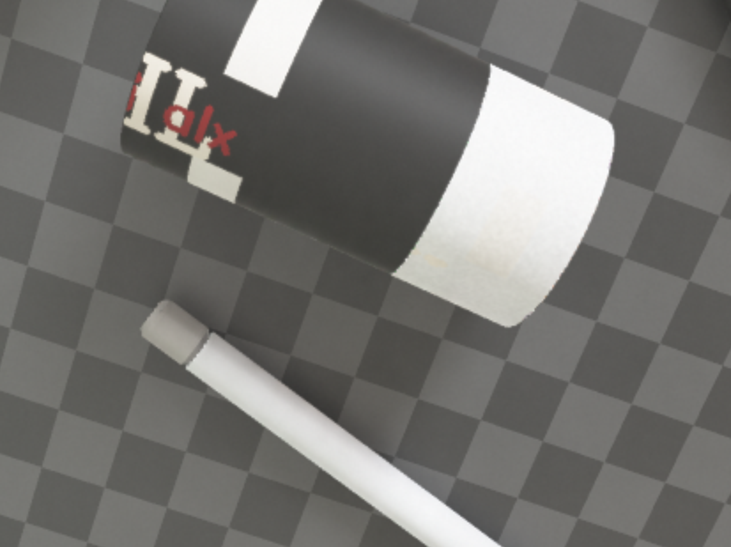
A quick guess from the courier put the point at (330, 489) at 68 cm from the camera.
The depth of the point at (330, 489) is 17.4 cm.
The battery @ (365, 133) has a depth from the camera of 12.6 cm.
